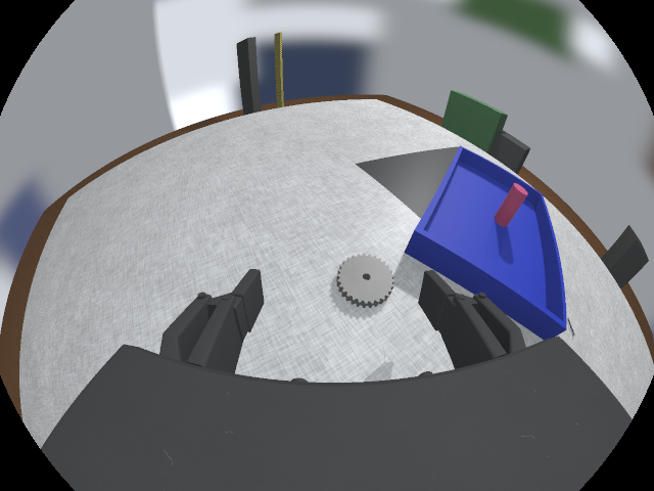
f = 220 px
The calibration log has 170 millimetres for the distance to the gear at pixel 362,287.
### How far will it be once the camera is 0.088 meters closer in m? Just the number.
0.082

